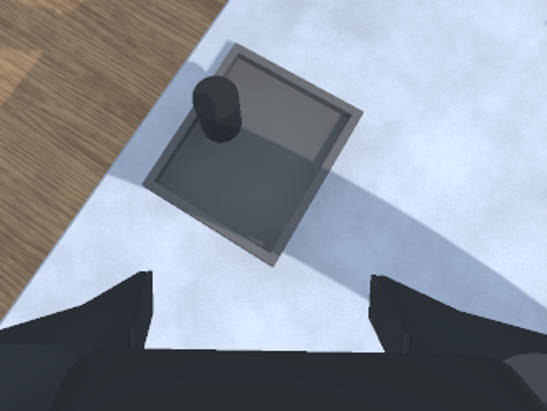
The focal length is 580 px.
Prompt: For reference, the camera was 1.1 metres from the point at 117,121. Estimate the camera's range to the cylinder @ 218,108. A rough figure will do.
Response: 0.3 metres.

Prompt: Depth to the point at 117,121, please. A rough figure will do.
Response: 1.1 metres.

